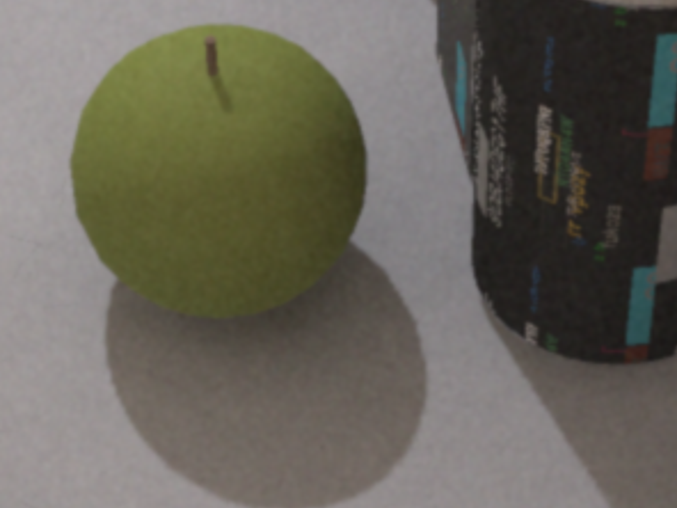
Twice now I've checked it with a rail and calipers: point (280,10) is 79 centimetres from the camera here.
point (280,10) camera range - 79 centimetres.
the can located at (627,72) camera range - 61.5 centimetres.
